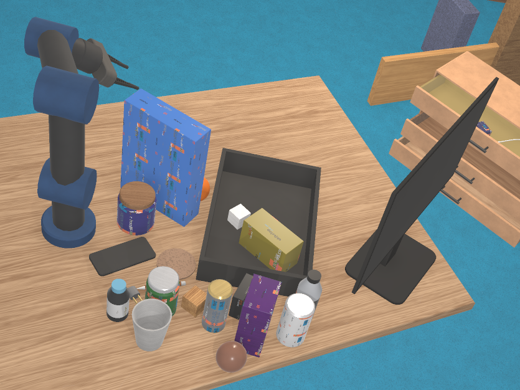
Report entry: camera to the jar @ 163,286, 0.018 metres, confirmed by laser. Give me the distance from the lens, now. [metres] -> 0.018 metres can't be right. It looks like about 1.69 metres.
